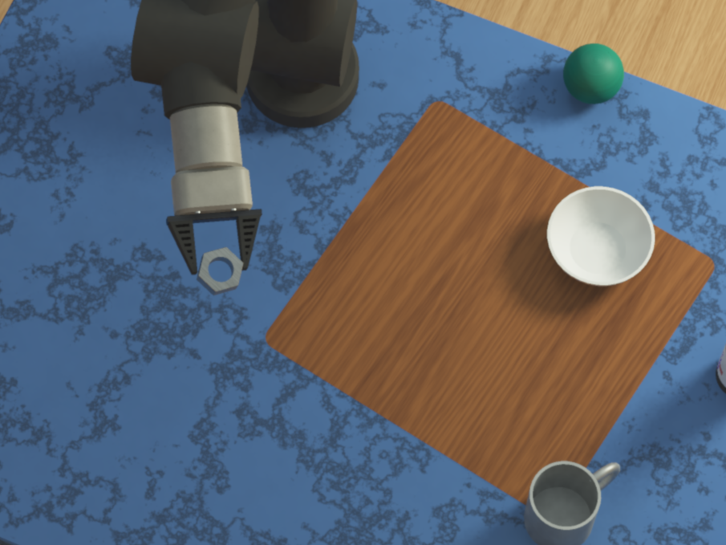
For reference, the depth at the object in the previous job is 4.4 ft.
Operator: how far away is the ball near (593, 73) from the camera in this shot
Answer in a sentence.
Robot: The depth is 8.6 ft.
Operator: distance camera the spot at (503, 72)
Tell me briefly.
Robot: 8.9 ft.
